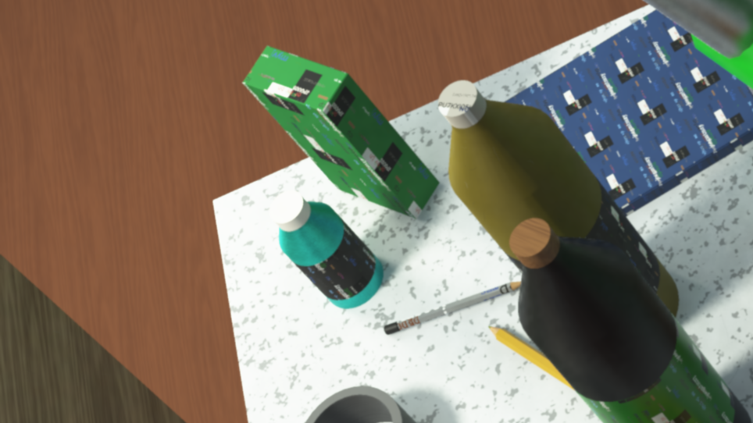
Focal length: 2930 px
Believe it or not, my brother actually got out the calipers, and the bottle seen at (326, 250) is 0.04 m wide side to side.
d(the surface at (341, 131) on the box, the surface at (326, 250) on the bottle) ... 0.08 m
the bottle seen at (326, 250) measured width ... 0.04 m
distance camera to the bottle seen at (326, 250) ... 1.83 m
